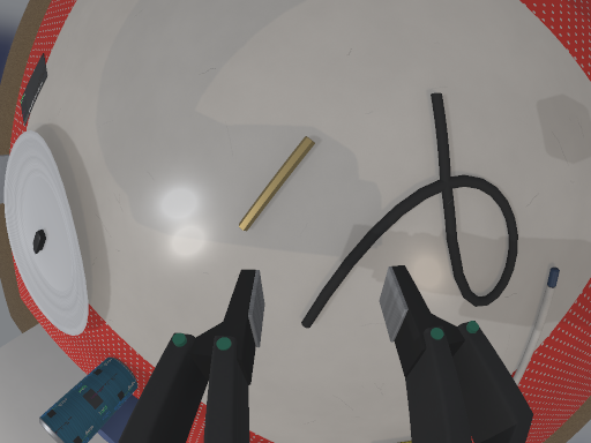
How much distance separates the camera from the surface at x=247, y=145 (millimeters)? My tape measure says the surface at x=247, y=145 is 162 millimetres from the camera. The distance from the camera to the surface at x=247, y=145 is 162 millimetres.
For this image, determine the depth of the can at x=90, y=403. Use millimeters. The can at x=90, y=403 sits 176 millimetres from the camera.
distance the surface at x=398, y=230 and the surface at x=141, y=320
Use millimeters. A straight line from the surface at x=398, y=230 to the surface at x=141, y=320 would be 252 millimetres long.
